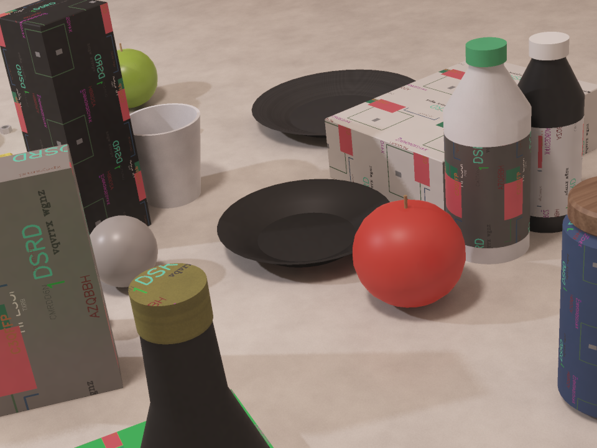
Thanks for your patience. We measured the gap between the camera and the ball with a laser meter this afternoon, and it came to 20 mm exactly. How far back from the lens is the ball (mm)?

I think there's been a mix-up: it looks like 777 mm, not 20 mm.

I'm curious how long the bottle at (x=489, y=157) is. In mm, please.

179 mm

